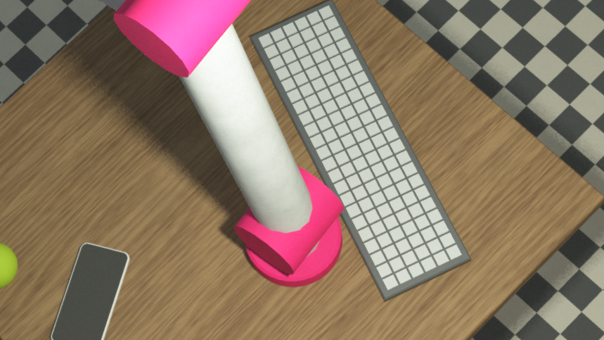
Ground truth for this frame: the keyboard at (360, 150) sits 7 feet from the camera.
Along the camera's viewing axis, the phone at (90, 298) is 7 feet out.
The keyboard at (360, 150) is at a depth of 7 feet.
